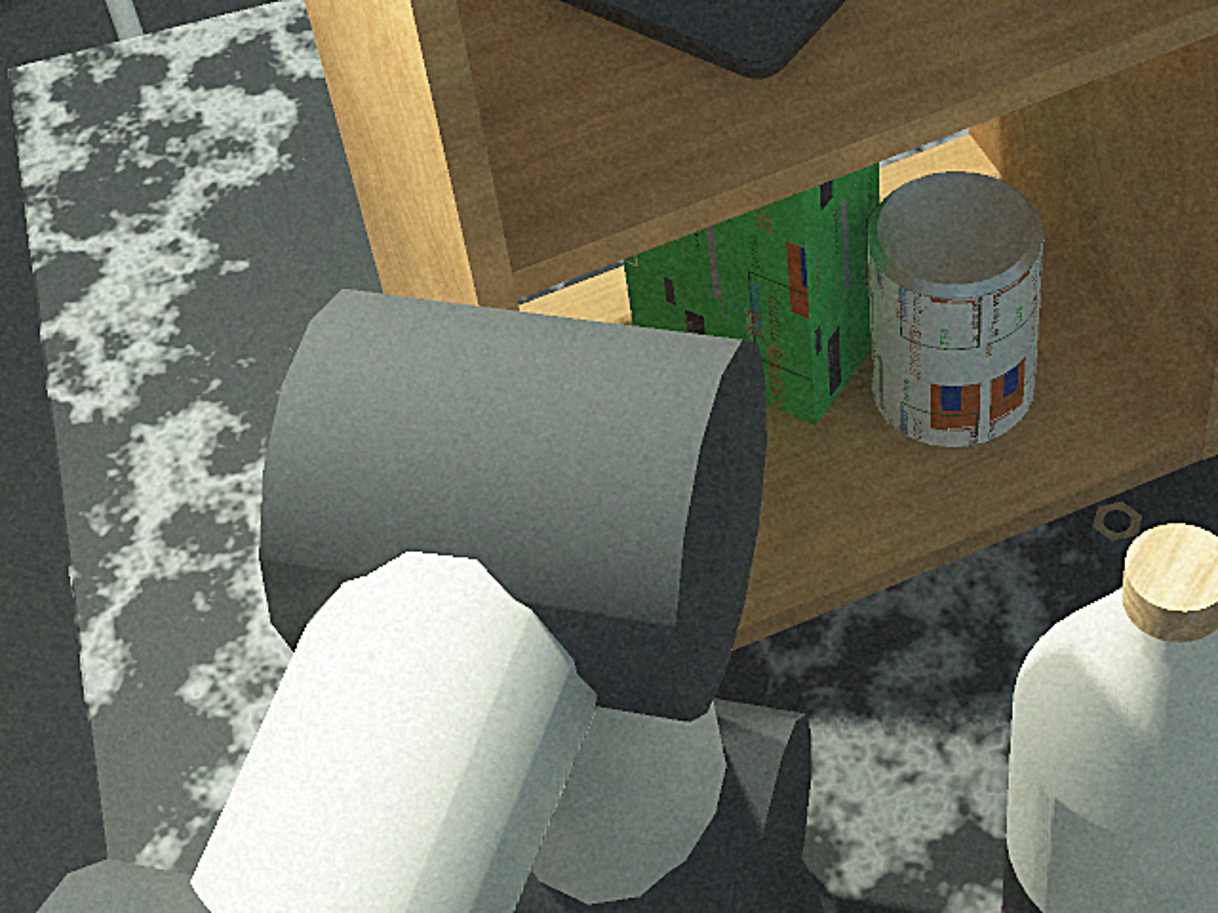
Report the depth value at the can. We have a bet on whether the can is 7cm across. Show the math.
Real span ~ 7.1 cm
Edge pixels: (870, 309), (1038, 309)
Apparent span = 1038 - 870 = 168 px
Focal length ~ 2360 px
Depth = focal length * real span / apparent span = 2360 * 7.1 / 168 = 99.7 cm
